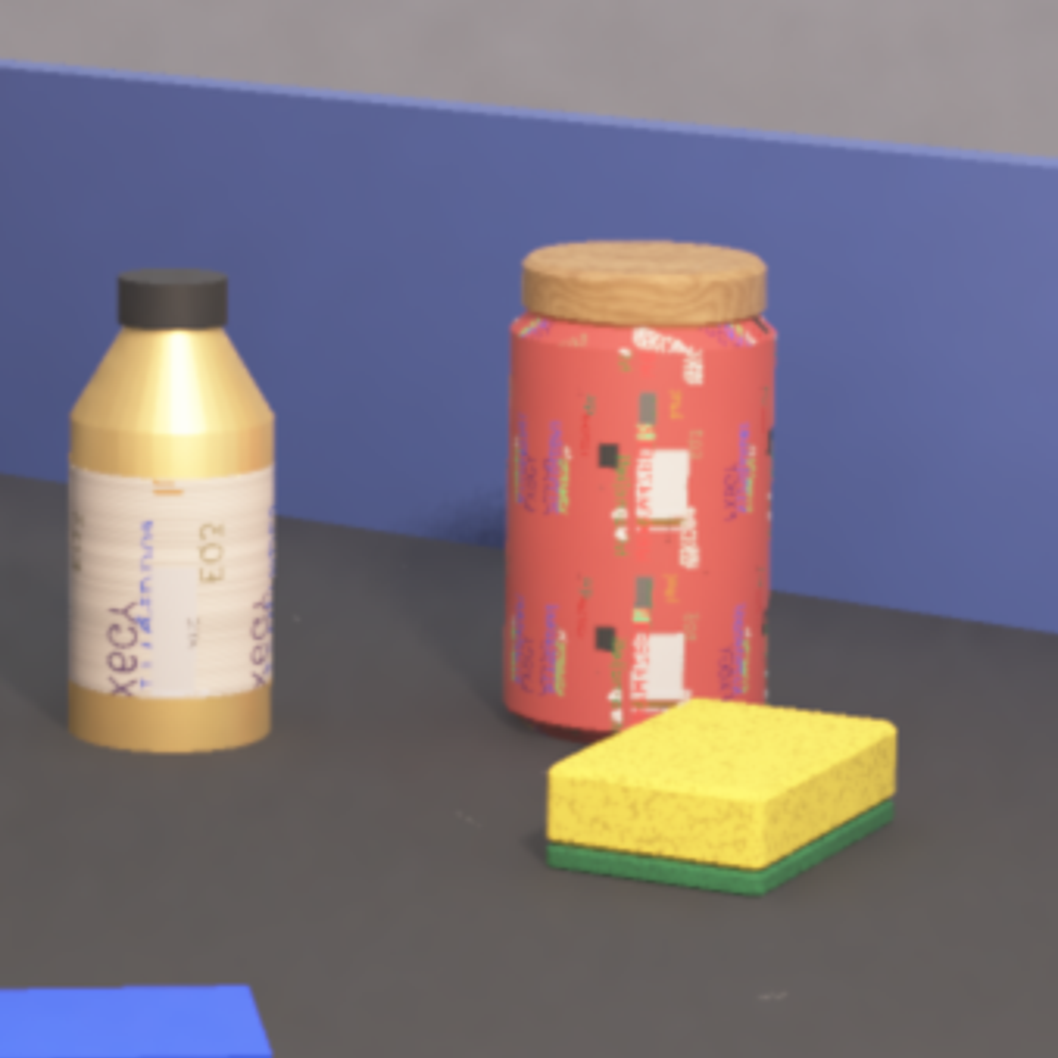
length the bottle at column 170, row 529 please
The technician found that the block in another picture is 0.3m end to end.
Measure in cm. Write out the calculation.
Distance: about 147.1 cm
Opposite edges: (171, 269), (171, 750)
Apparent size = 750 - 269 = 481 px
Focal length: about 5430 px
Real size = distance * apparent size / focal length = 147.1 * 481 / 5430 = 13.0 cm
